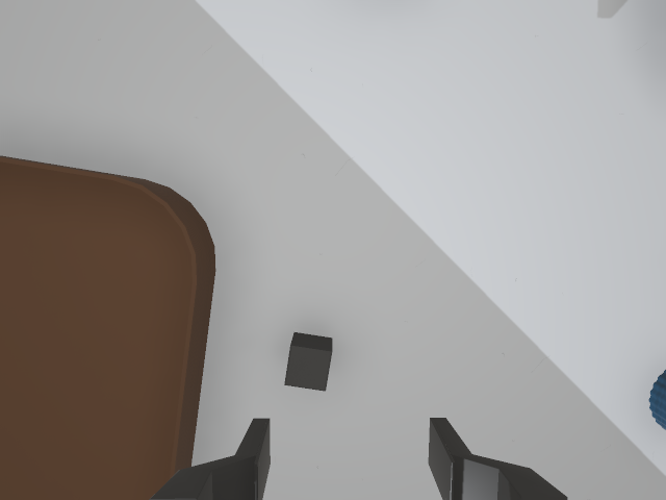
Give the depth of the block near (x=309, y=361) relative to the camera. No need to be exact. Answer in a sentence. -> In camera coordinates, the block near (x=309, y=361) has a depth of 23 cm.
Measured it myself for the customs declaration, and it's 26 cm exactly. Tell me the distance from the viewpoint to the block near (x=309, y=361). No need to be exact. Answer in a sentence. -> The block near (x=309, y=361) is at a depth of 26 cm.
